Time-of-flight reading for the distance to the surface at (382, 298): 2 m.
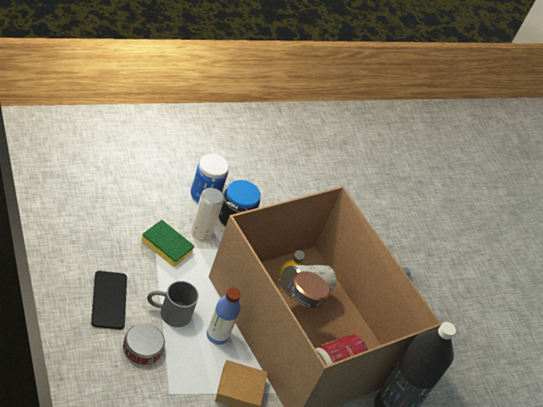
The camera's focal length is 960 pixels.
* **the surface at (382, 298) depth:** 2 m
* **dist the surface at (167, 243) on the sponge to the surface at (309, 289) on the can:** 0.4 m
